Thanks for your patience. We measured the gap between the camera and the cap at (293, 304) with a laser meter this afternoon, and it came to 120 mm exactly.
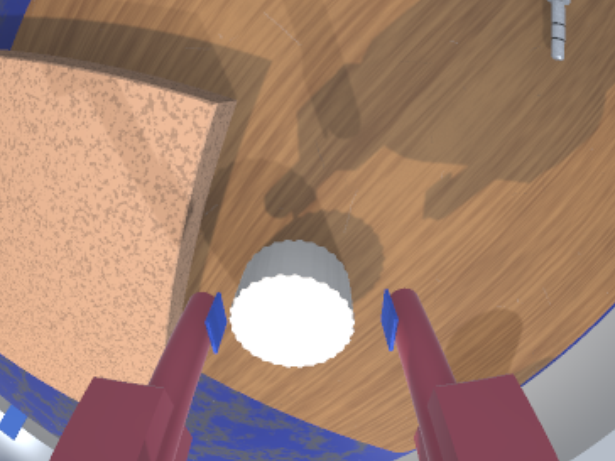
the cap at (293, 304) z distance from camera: 120 mm
